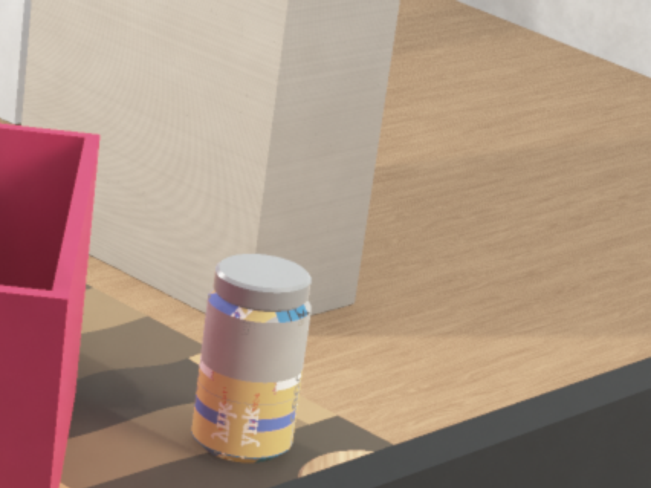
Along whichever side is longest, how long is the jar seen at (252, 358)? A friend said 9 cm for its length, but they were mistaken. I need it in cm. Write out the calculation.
Depth ≈ 133.3 cm
Edge pixels: (237, 461), (266, 255)
Apparent size = √((266 − 237)² + (461 − 255)²) = 208 px
Focal length ≈ 2250 px
Physical size = depth × apparent size ÷ focal length = 133.3 × 208 ÷ 2250 = 12.3 cm
